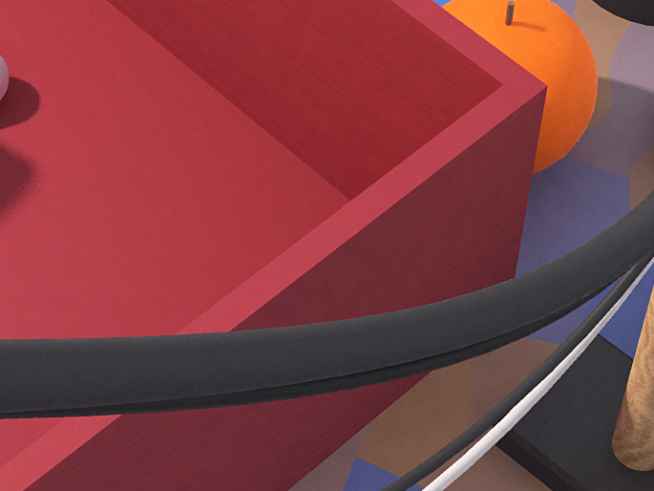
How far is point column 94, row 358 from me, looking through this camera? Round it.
0.33 m
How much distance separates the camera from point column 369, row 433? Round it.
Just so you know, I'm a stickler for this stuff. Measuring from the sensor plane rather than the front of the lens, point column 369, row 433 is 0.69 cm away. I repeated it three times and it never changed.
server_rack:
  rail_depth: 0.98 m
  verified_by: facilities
0.69 cm can't be right. It looks like about 0.69 m.
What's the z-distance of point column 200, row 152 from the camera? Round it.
0.75 m
